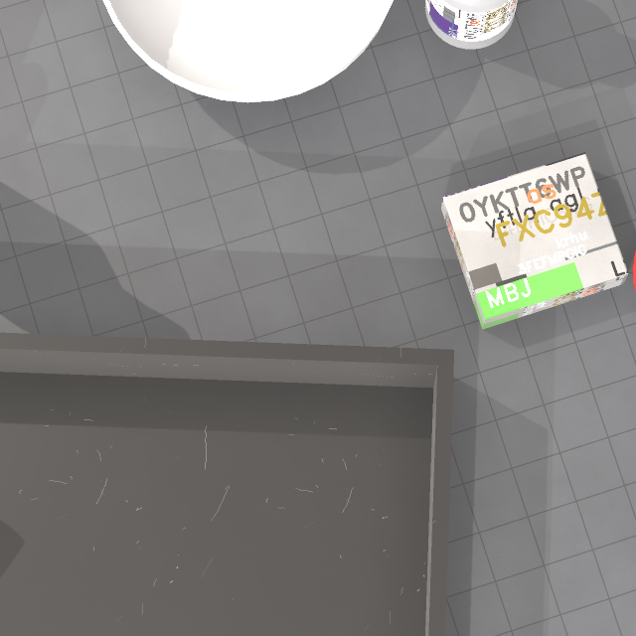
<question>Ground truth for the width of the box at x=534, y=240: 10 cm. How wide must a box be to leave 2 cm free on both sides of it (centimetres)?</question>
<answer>14</answer>
